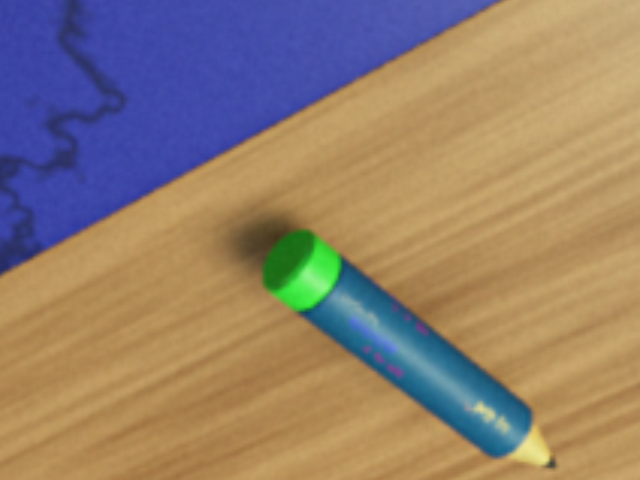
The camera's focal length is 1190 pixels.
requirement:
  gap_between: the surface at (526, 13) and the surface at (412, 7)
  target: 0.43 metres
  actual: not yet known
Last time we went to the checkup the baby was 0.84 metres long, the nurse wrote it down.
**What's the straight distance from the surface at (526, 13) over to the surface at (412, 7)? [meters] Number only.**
0.021

